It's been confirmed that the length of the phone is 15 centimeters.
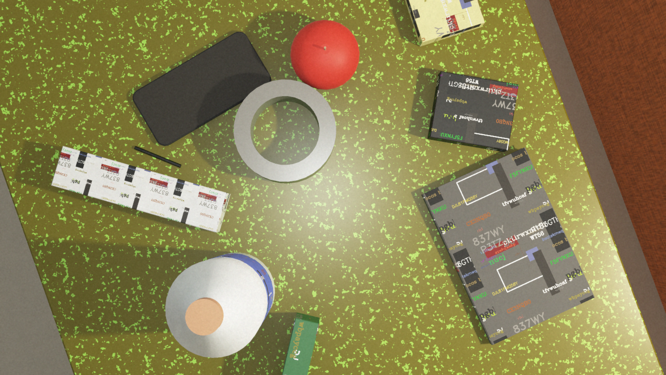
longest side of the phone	15 centimeters
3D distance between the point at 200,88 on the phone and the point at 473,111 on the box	31 centimeters
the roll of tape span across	12 centimeters
